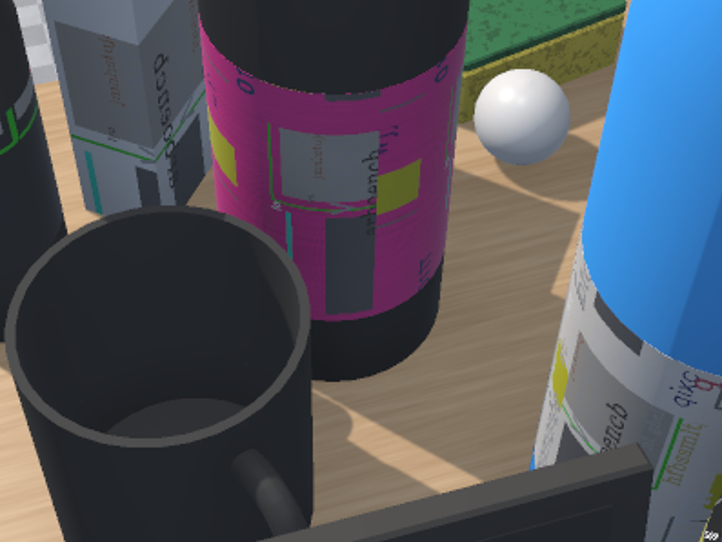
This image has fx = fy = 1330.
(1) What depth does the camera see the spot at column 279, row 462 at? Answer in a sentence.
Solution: The depth at the spot at column 279, row 462 is 16.4 inches.
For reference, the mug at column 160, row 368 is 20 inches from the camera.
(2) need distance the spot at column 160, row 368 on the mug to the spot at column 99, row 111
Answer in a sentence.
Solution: The distance from the spot at column 160, row 368 on the mug to the spot at column 99, row 111 is 4.3 inches.
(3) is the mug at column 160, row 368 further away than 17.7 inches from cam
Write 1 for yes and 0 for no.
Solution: 1
